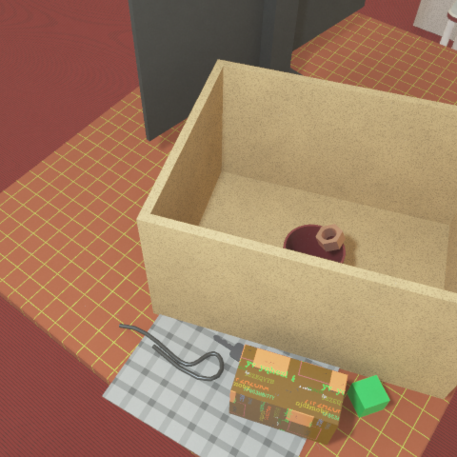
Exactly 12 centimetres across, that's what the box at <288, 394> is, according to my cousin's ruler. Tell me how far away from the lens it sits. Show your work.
True size = 12.0 cm (given)
Edge pixels: (234, 379), (340, 411)
Size in the image = √((340 - 234)² + (411 - 379)²) = 111 px
Focal length ≈ 560 px
Depth = focal length · true size / size in the image = 560 · 12.0 / 111 = 60.5 cm
